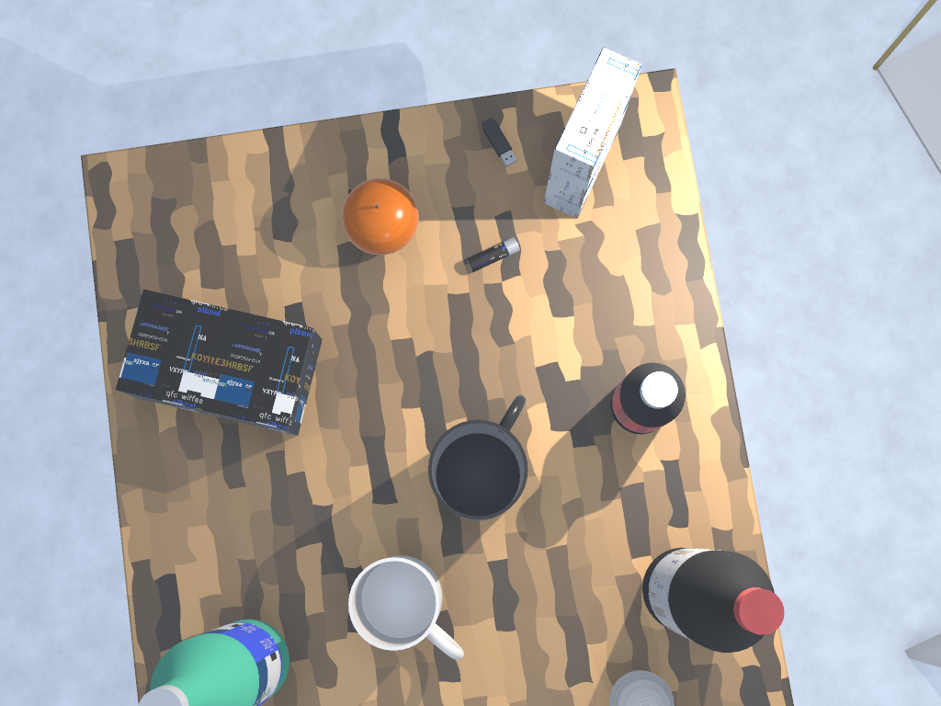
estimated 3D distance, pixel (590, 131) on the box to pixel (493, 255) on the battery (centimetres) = 18.3
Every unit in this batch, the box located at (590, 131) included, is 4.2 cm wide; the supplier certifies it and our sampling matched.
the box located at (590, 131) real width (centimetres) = 4.2
